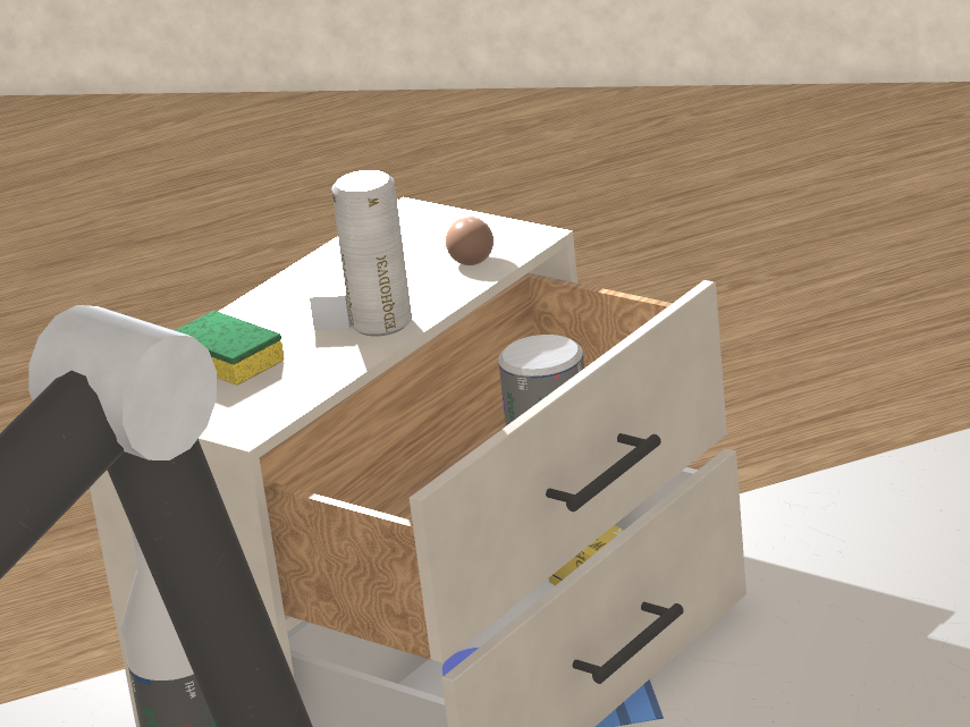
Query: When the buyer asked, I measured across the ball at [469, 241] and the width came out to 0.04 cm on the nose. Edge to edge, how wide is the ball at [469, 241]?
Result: It looks closer to 0.04 m, so I'd double-check that 0.04 cm.
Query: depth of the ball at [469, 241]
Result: 2.69 m
